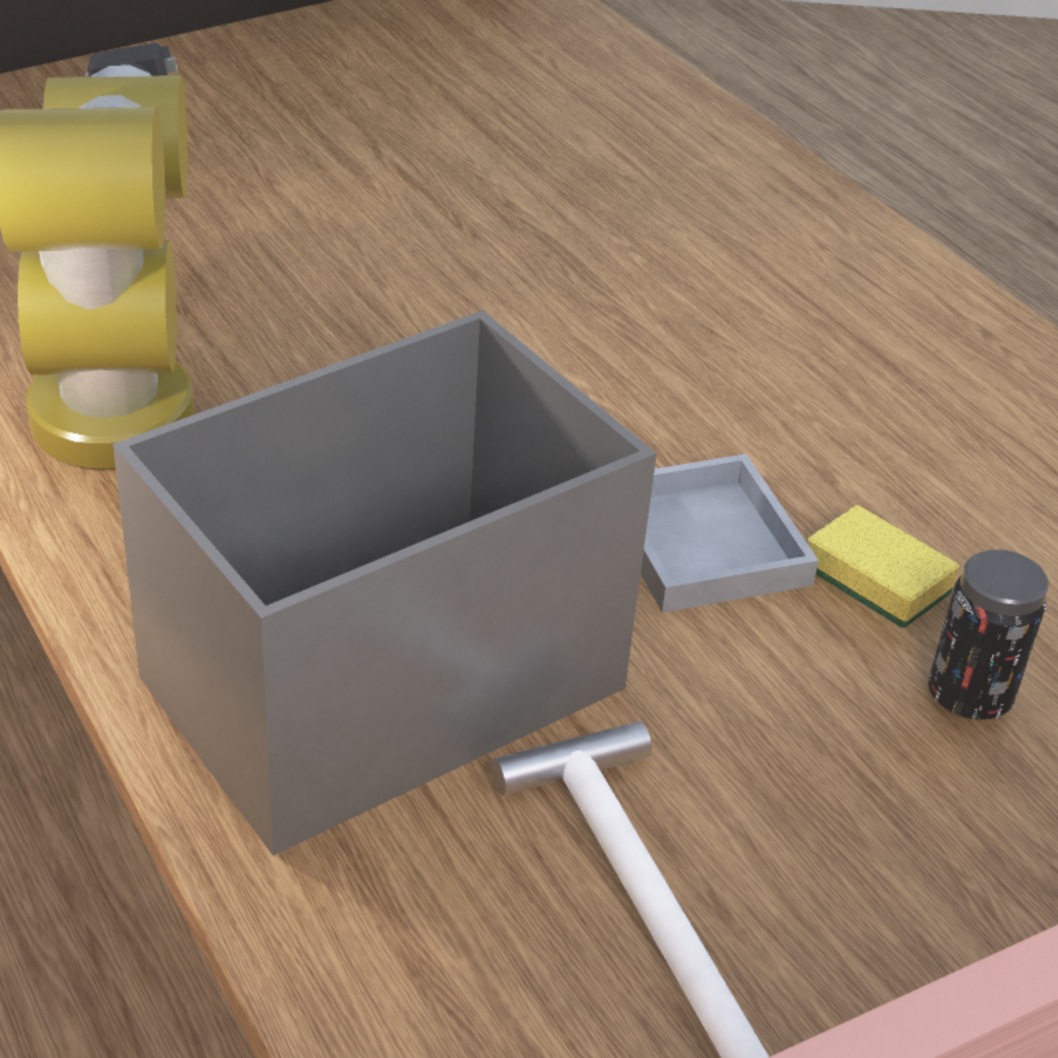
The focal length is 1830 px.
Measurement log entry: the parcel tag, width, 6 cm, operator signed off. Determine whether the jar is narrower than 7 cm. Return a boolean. true
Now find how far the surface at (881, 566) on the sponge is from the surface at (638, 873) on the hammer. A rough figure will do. 37 cm
